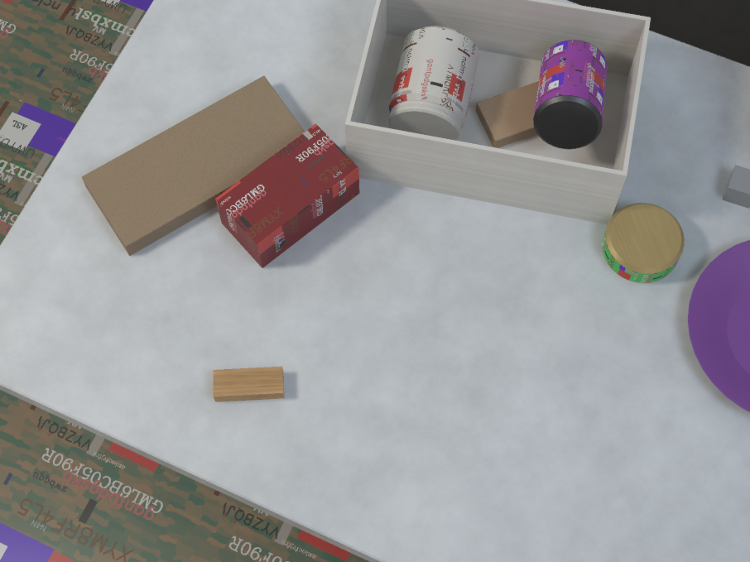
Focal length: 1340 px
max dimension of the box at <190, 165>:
24 centimeters
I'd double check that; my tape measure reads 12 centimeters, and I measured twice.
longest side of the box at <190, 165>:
12 centimeters
